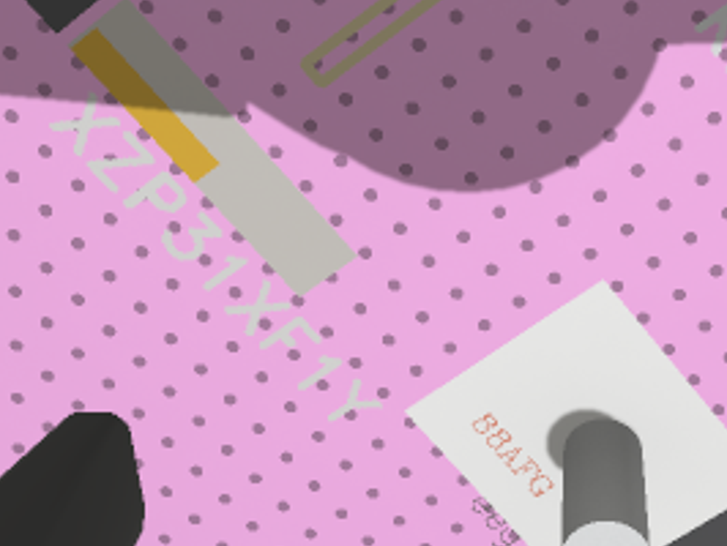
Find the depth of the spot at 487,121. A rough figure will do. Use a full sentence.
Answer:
Relative to the camera, the spot at 487,121 sits at a depth of 21 cm.
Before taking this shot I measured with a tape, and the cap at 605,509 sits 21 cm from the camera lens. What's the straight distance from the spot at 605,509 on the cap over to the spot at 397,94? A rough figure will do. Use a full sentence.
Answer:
The distance from the spot at 605,509 on the cap to the spot at 397,94 is 8 cm.
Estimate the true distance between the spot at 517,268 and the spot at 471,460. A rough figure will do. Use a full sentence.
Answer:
Measured point to point, the spot at 517,268 and the spot at 471,460 are 4 cm apart.
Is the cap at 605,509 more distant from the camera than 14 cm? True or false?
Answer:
True.
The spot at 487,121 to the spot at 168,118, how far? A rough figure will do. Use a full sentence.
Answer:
Between the spot at 487,121 and the spot at 168,118, the distance is 6 cm.
